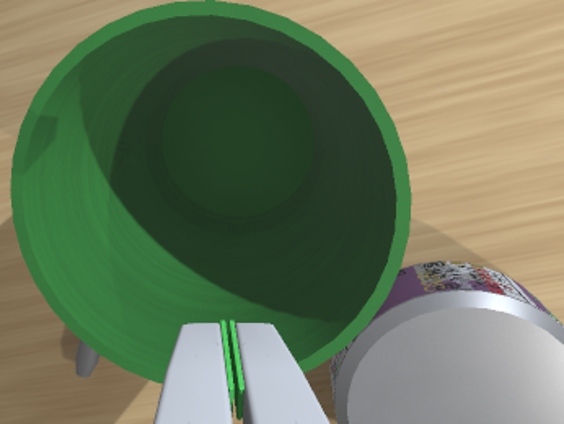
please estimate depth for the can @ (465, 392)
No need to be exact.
approximately 21 centimeters
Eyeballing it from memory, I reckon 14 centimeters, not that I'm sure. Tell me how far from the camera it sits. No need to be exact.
approximately 21 centimeters
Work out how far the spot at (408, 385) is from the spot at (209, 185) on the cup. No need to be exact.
approximately 10 centimeters
